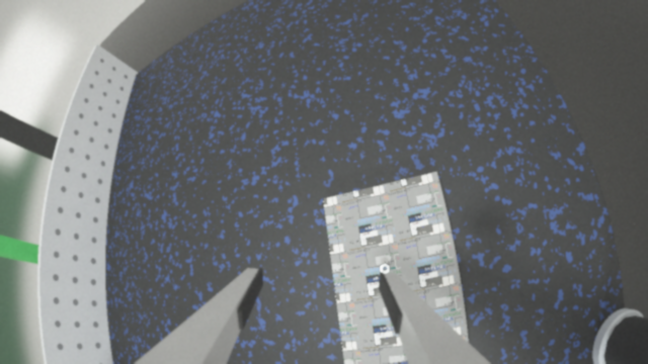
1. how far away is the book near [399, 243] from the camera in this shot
About 31.5 cm
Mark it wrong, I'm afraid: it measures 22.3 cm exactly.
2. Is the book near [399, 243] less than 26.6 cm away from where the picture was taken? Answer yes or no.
Yes
